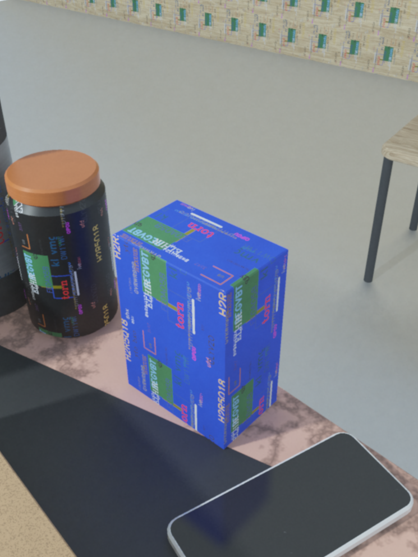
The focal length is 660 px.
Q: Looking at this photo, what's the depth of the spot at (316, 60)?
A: 3.852m
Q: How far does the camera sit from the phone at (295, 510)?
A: 0.425m
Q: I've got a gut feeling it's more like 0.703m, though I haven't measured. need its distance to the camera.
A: 0.425m
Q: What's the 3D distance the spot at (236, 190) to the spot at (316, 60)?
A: 1.641m
